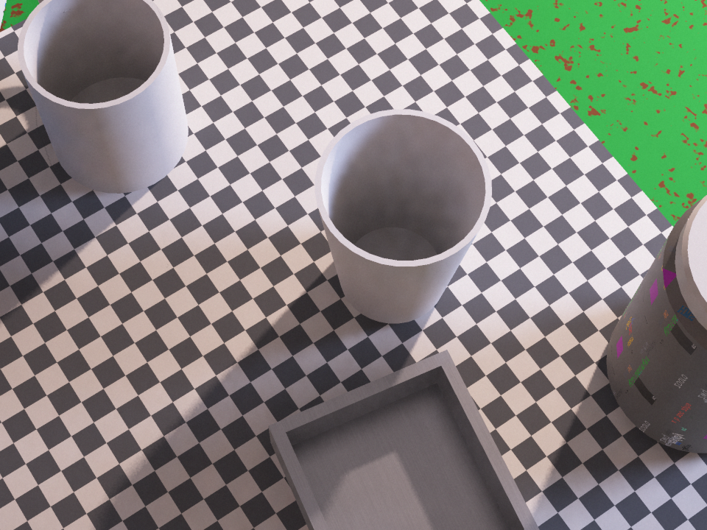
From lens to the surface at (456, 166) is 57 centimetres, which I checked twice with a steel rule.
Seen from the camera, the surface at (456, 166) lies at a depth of 57 centimetres.
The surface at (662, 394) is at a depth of 55 centimetres.
